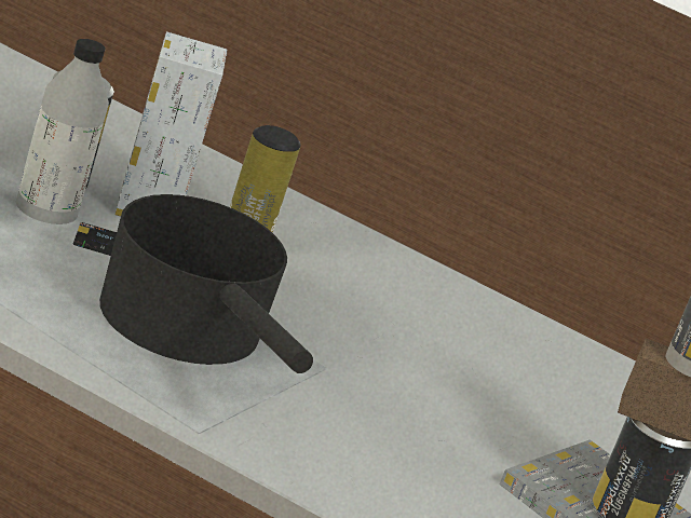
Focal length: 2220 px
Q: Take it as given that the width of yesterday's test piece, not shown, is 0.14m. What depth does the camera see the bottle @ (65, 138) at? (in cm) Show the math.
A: Real span ≈ 6.5 cm
Edges: (37, 122), (98, 139)
Span in the image = √((98 - 37)² + (139 - 122)²) = 63 px
Depth = focal length · real span / span in the image = 2220 · 6.5 / 63 = 229.0 cm
